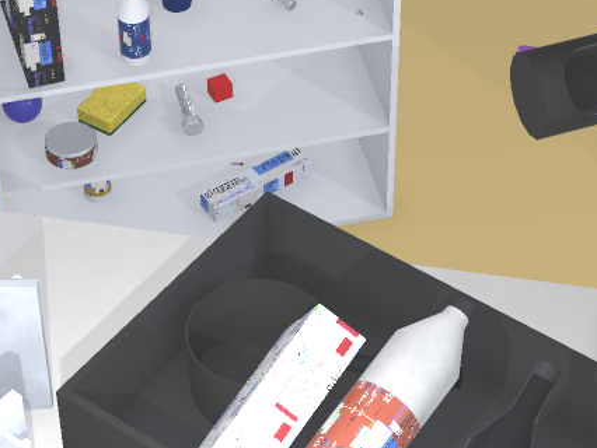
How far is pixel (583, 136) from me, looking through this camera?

388 centimetres

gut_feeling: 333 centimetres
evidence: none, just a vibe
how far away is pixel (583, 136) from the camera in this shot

388 centimetres

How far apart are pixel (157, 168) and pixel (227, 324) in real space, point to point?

92 centimetres

